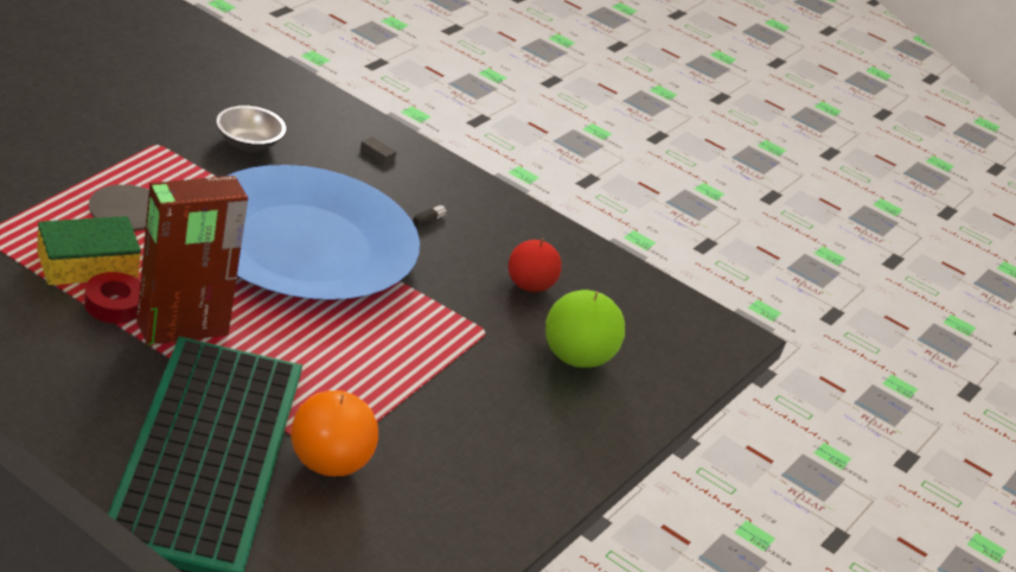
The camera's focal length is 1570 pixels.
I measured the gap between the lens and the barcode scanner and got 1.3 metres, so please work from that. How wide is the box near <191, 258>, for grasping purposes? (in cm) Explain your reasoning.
Depth ≈ 155.3 cm
Opposite edges: (142, 255), (238, 264)
Size in pixels = √((238 - 142)² + (264 - 255)²) = 96 px
Real size = depth · size in pixels / focal length = 155.3 · 96 / 1570 = 9.5 cm
